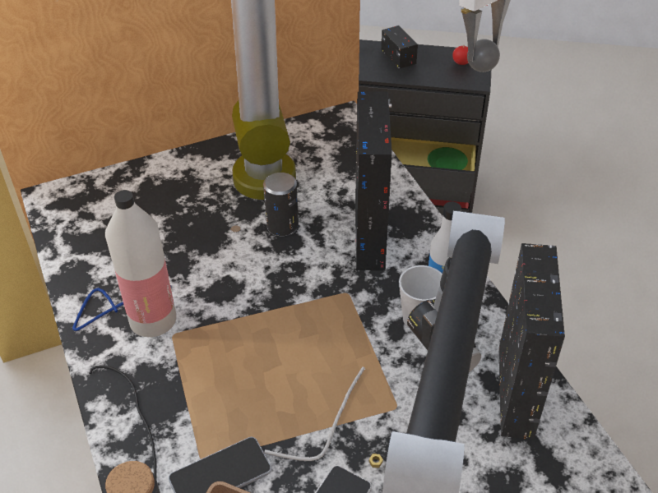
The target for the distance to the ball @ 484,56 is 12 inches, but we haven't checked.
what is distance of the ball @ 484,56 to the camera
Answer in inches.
About 68.8 inches from the camera.
